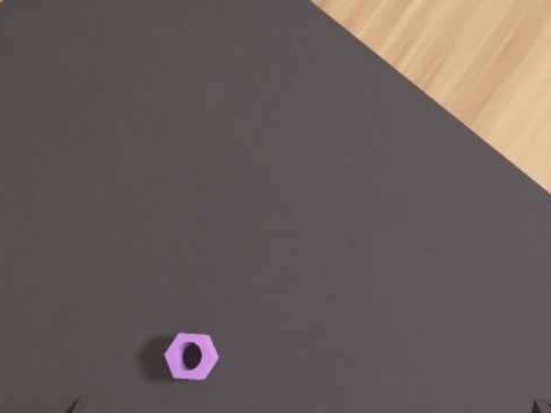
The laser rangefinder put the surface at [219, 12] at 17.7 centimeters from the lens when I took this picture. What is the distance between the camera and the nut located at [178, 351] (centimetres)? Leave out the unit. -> 14.9
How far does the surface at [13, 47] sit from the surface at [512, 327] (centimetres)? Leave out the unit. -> 16.5
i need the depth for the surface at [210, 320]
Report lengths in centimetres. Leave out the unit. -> 15.3
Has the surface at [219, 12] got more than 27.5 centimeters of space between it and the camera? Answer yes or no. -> no
